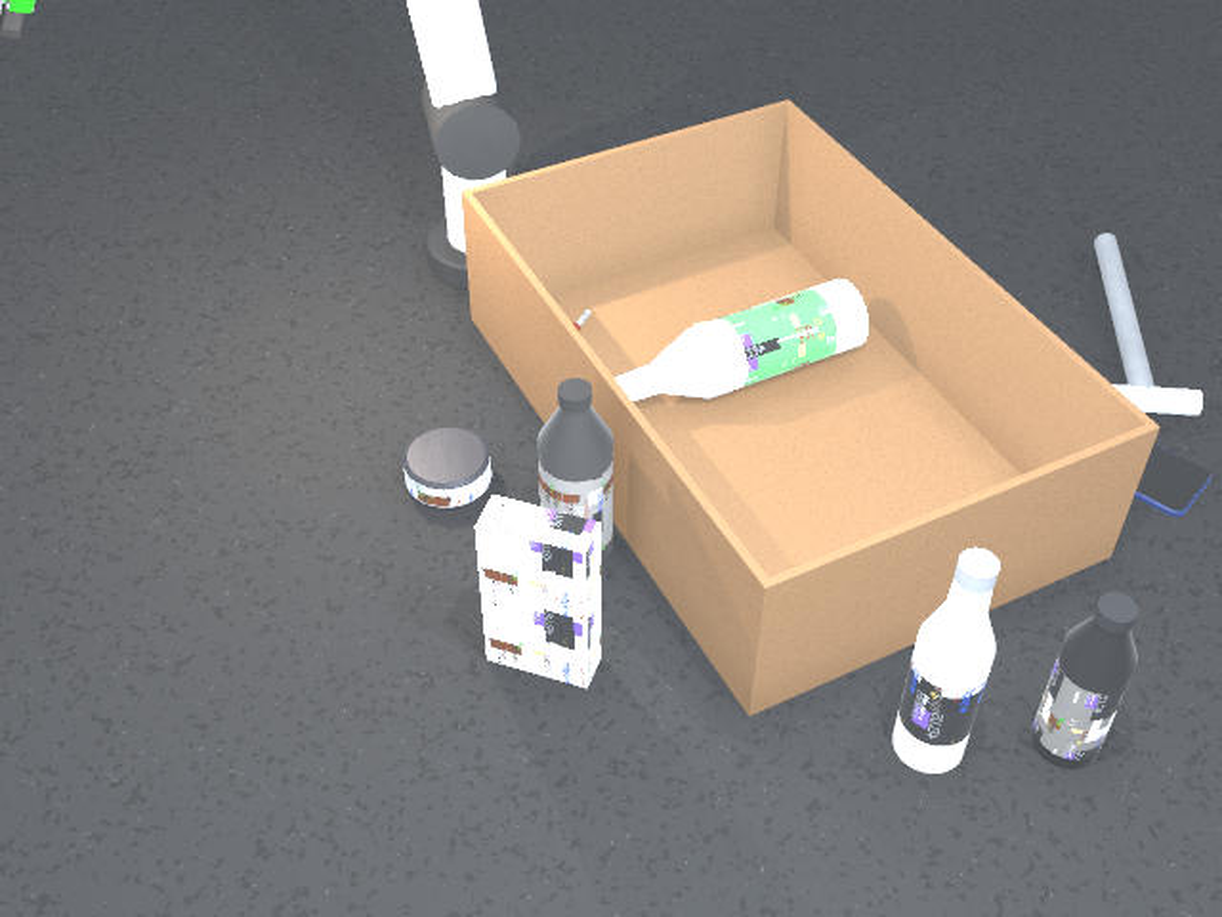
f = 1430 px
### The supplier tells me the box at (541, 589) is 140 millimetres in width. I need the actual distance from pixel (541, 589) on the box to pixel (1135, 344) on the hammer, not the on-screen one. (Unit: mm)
1045 millimetres

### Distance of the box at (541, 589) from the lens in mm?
1617 millimetres

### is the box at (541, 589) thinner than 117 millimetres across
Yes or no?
no

